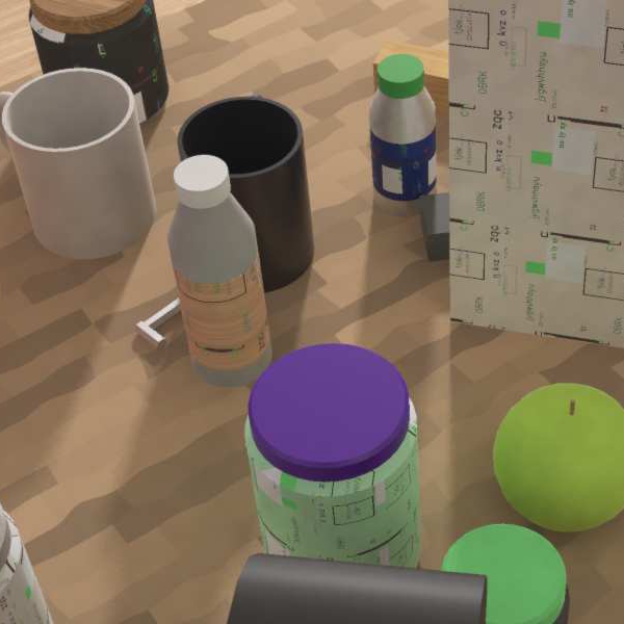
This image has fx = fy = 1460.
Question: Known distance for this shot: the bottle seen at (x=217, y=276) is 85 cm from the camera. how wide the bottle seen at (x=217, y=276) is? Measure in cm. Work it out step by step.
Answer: Depth = 85.0 cm (your figure)
Edges: (175, 279), (259, 262)
Span in the image = √((259 − 175)² + (279 − 262)²) = 86 px
Actual span = depth × span in the image ÷ focal length = 85.0 × 86 ÷ 1460 = 5.0 cm
